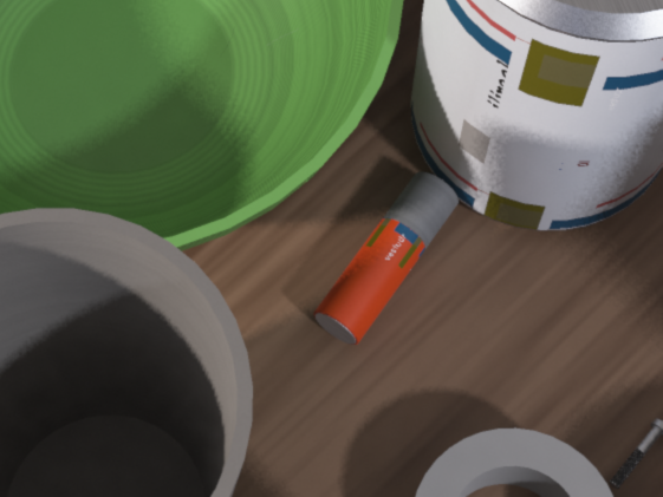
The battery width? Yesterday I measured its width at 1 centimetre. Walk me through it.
Real span = 1.0 cm, as given
So the width is 1.0 cm.
